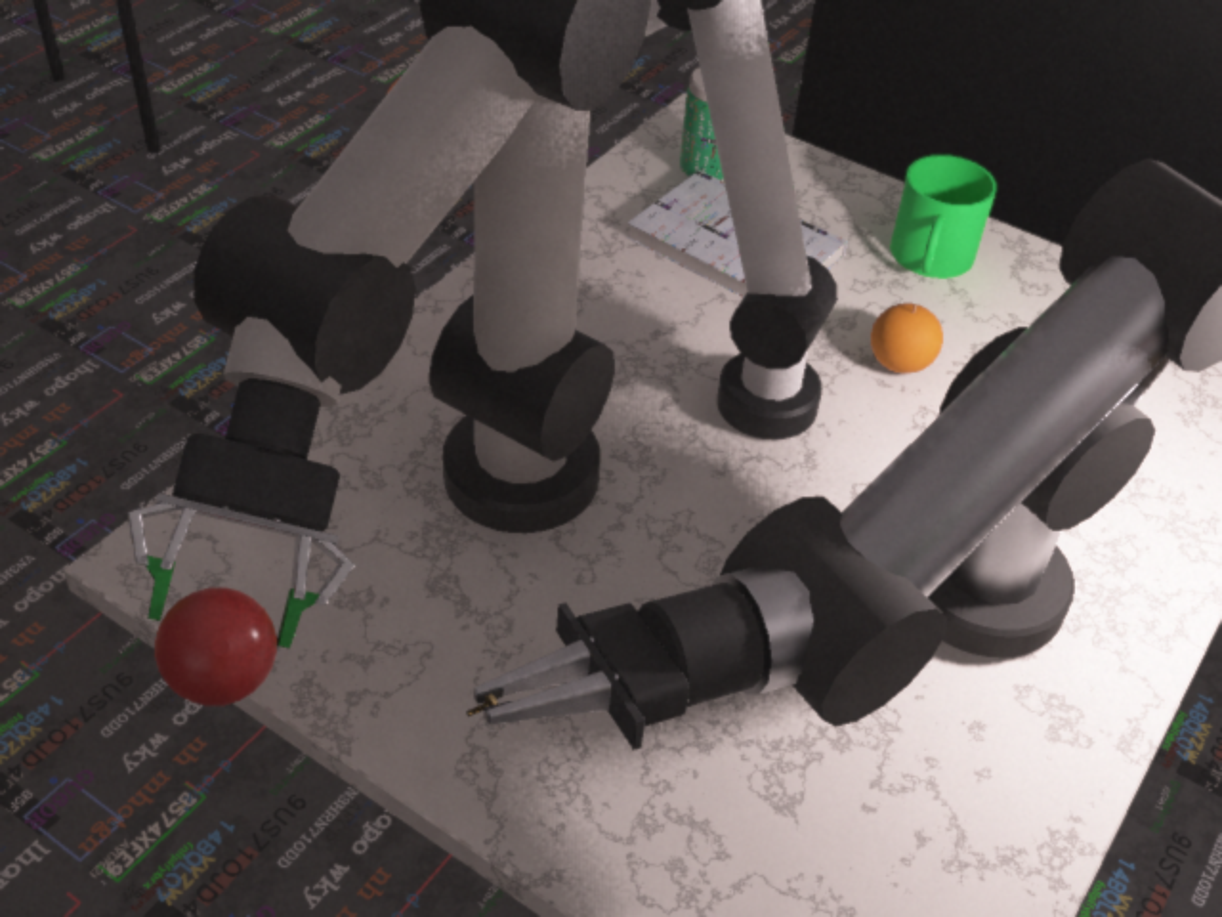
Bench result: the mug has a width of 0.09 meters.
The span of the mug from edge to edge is 0.09 meters.
